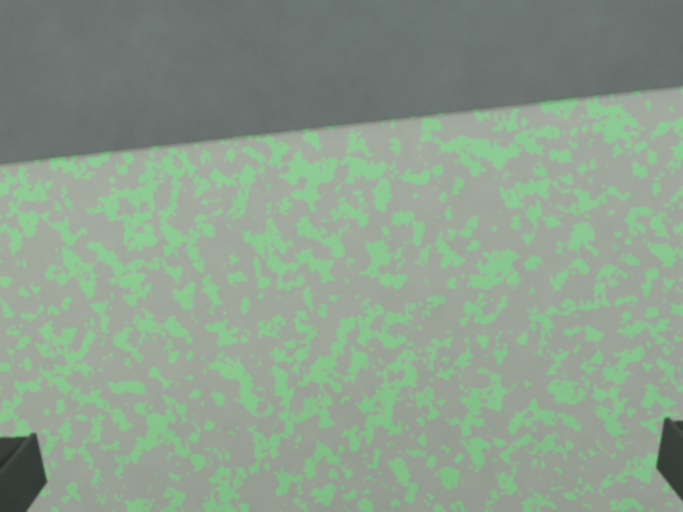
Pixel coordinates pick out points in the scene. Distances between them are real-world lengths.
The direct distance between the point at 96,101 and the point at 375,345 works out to 10.2 cm.
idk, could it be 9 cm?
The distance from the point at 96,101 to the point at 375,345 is 10.2 cm.
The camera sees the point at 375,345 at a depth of 15.6 cm.
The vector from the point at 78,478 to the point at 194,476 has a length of 3.4 cm.
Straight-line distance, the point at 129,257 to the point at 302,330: 5.2 cm.
